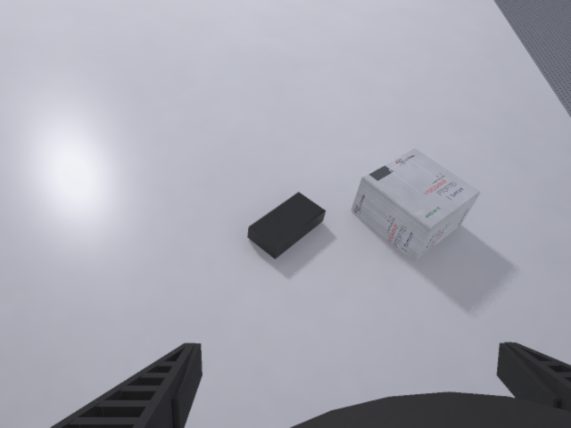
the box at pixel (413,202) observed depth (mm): 299
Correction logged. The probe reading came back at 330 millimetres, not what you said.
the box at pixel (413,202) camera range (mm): 330
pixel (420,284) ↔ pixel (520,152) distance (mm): 231
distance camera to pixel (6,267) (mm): 291
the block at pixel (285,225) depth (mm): 330
